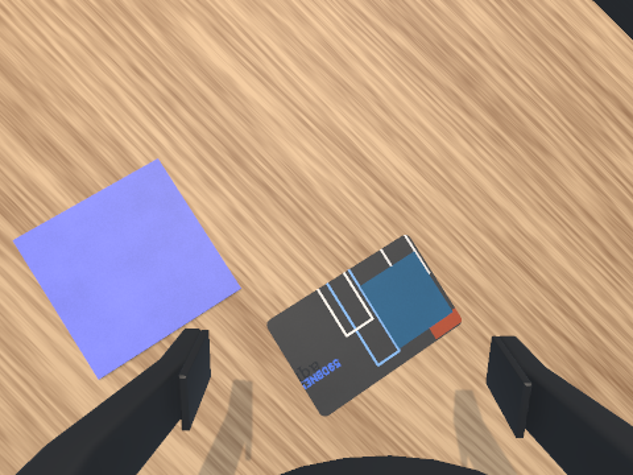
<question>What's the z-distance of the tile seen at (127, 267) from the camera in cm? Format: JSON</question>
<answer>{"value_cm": 24}</answer>
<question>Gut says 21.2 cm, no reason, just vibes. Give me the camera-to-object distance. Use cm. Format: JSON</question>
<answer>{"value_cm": 24}</answer>
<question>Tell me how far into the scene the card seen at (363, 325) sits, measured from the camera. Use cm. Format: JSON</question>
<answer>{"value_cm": 25.1}</answer>
